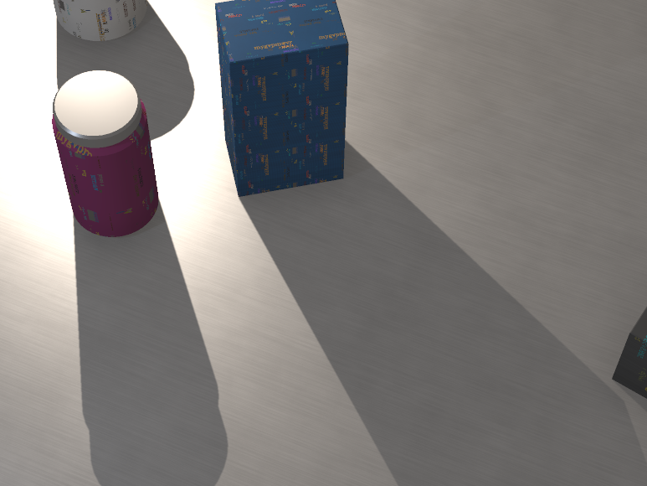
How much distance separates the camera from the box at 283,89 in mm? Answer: 1171
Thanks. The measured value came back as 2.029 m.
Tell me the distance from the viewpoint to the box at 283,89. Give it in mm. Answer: 2029
